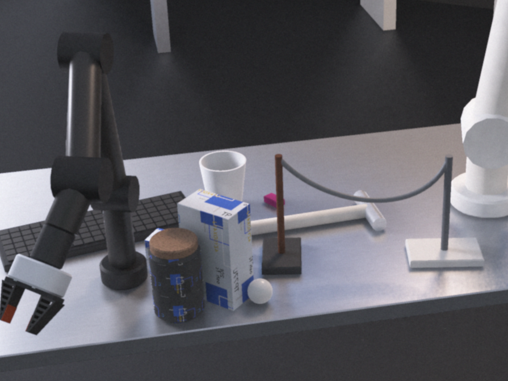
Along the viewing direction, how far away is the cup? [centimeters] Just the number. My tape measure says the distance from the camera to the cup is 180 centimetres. 180
